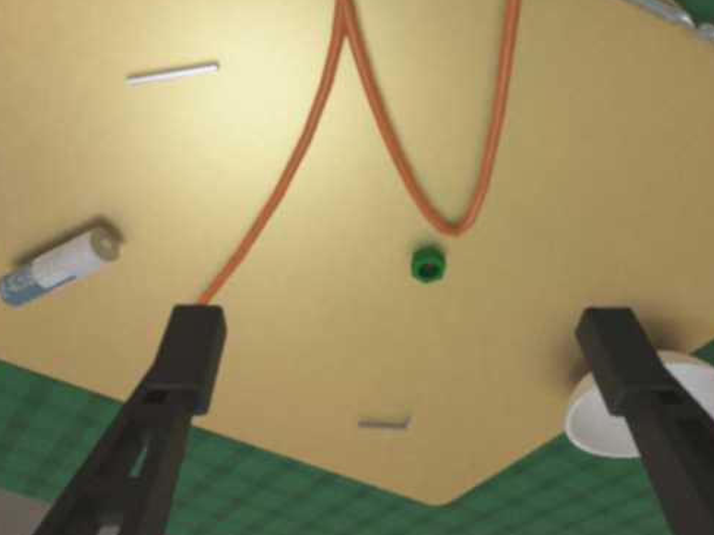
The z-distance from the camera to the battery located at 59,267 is 26.1 centimetres.
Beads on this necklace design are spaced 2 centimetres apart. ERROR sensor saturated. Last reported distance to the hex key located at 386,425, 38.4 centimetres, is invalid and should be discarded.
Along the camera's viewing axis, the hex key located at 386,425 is 37.4 centimetres out.
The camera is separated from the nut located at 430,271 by 28 centimetres.
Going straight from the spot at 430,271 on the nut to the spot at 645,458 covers 20.3 centimetres.
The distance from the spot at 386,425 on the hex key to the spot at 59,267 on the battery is 22.7 centimetres.
